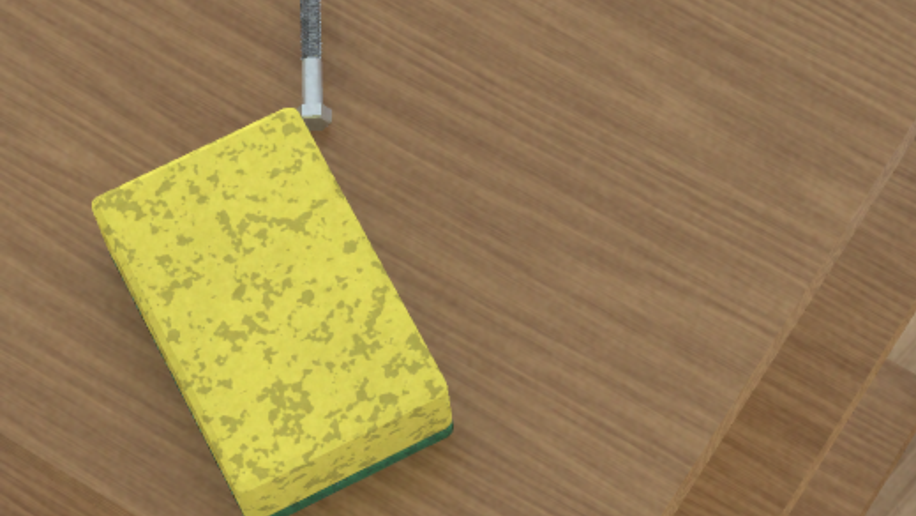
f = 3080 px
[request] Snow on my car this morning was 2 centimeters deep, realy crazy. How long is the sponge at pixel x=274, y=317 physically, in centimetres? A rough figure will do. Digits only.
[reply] 10
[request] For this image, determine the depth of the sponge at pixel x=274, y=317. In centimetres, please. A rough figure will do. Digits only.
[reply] 82
